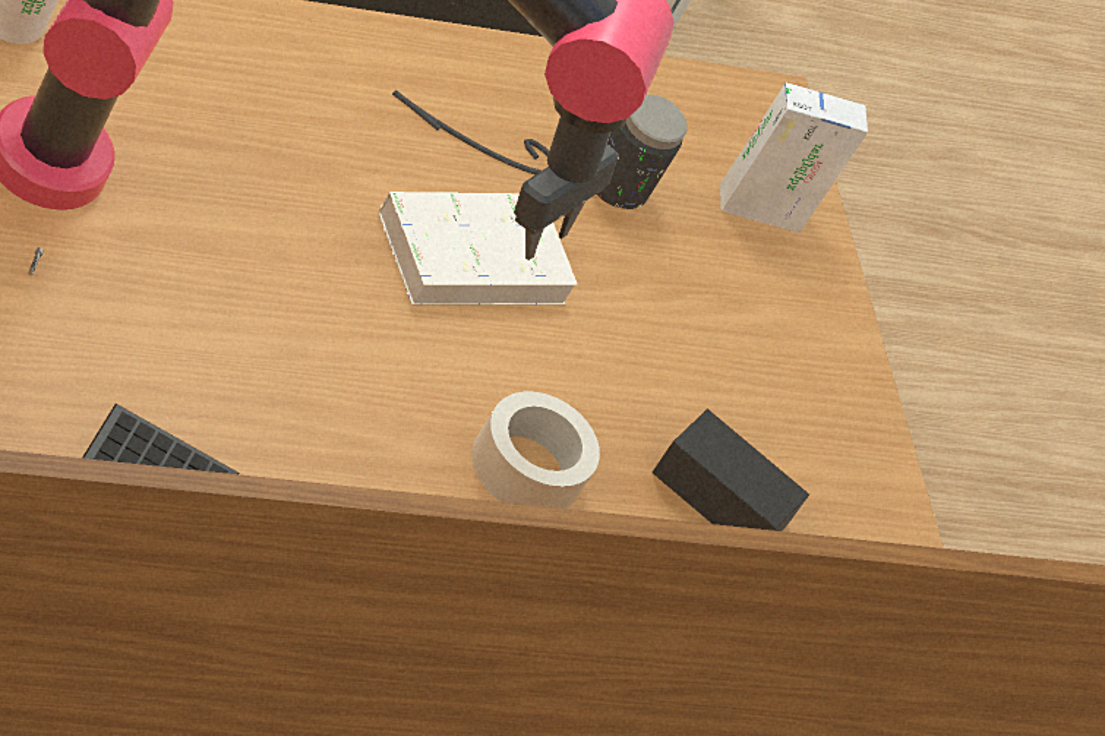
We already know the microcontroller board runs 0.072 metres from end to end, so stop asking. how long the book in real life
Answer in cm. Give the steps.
Distance ≈ 393.6 cm
Endpoints: (391, 248), (562, 248)
Size in the image = 562 − 391 = 171 px
Focal length ≈ 4000 px
Actual size = distance × size in the image ÷ focal length = 393.6 × 171 ÷ 4000 = 16.8 cm
